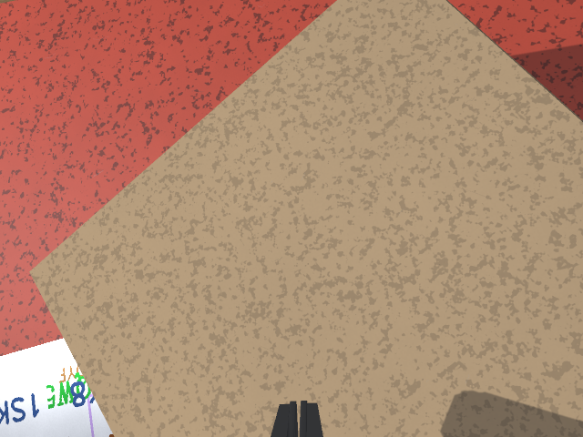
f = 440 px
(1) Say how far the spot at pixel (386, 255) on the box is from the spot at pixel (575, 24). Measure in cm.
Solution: 18.1 cm.
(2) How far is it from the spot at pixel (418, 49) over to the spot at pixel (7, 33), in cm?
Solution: 33.1 cm.
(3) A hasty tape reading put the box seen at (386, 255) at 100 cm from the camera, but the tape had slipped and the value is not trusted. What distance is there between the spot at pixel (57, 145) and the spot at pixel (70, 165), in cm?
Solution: 1.9 cm.
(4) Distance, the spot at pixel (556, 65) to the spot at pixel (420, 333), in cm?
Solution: 17.4 cm.
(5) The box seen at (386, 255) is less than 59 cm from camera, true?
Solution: Yes.
